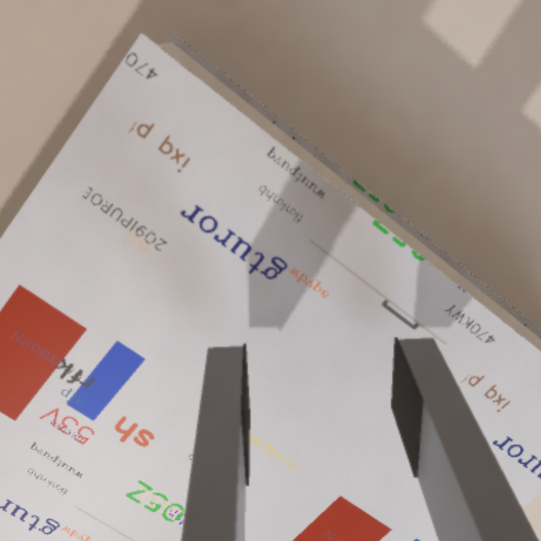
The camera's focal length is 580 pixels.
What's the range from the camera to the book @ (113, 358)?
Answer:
13.5 centimetres
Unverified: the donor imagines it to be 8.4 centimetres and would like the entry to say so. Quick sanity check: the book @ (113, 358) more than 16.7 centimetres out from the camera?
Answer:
no
